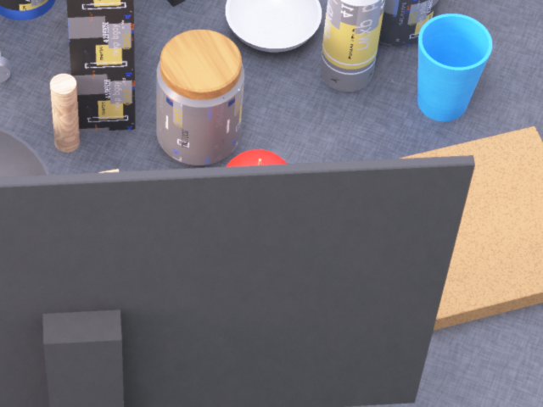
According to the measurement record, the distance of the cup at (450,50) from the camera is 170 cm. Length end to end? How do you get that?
Distance from the camera = 170.0 cm (from the question)
Edges: (453, 120), (455, 15)
Size in the image = √((455 - 453)² + (120 - 15)²) = 105 px
Focal length ≈ 1750 px
Real size = distance from the camera × size in the image / focal length = 170.0 × 105 / 1750 = 10.2 cm
